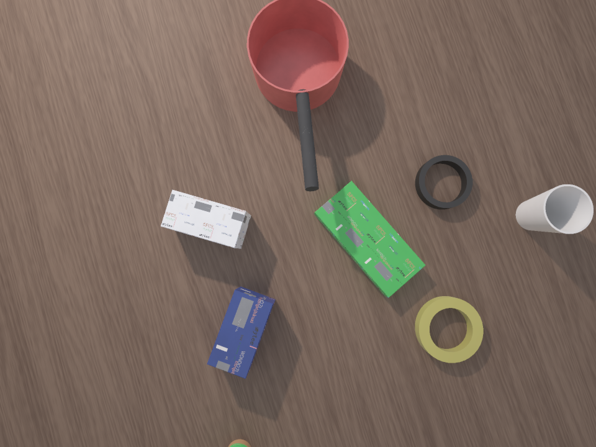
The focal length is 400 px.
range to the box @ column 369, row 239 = 0.7 metres
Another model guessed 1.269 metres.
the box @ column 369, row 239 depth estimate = 0.7 metres
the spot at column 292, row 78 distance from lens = 0.752 metres
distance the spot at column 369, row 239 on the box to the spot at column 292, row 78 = 0.337 metres
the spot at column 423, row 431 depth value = 0.705 metres
